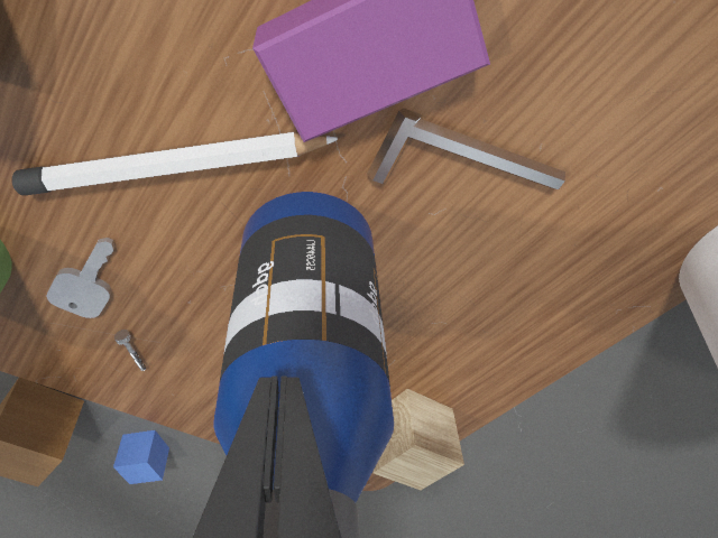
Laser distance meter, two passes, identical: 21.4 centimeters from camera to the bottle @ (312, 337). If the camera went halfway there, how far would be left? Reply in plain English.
Going by the figure you gave, it's 10.7 centimeters.
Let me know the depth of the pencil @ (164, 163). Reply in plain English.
25.7 centimeters.
